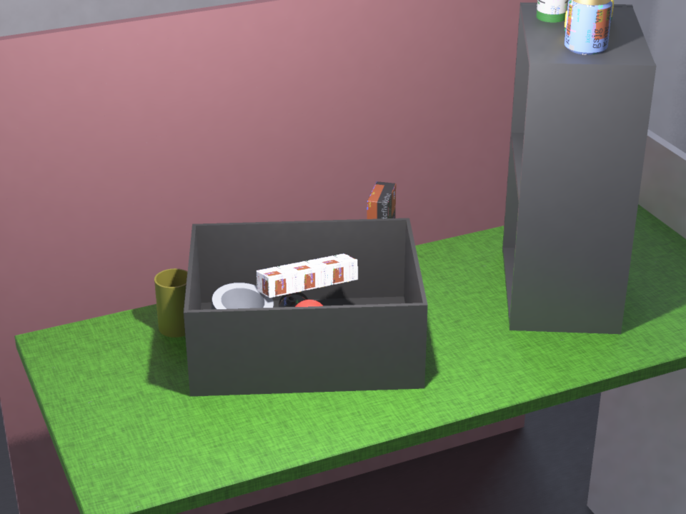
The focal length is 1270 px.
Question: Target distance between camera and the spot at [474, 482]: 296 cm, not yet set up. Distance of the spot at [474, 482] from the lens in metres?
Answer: 3.33 meters

